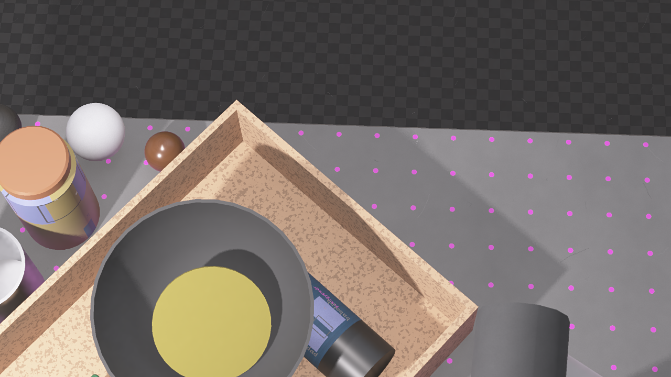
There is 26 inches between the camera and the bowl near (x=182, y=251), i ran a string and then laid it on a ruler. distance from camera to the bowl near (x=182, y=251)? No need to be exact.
26 inches
